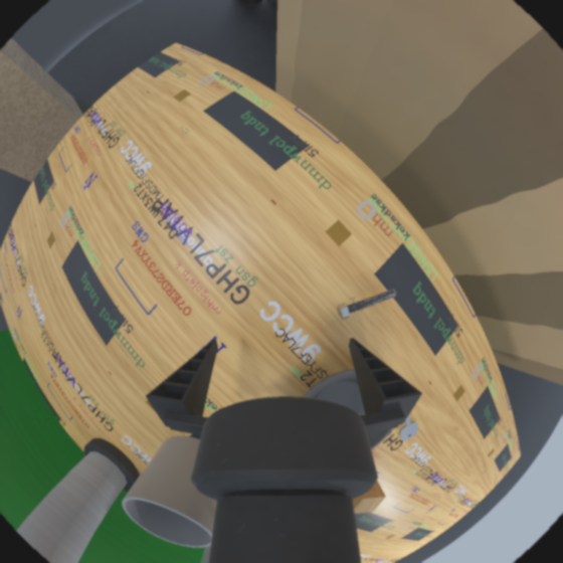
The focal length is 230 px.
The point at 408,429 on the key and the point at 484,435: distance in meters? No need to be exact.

0.2 metres.

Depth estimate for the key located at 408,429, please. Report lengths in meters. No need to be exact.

0.19 metres.

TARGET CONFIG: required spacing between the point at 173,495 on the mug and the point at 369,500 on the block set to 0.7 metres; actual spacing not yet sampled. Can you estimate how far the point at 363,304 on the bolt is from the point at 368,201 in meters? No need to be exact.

0.1 metres.

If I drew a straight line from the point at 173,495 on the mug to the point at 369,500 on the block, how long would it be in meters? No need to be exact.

0.21 metres.

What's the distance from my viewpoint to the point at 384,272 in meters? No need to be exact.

0.2 metres.

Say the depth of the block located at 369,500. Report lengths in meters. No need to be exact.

0.16 metres.

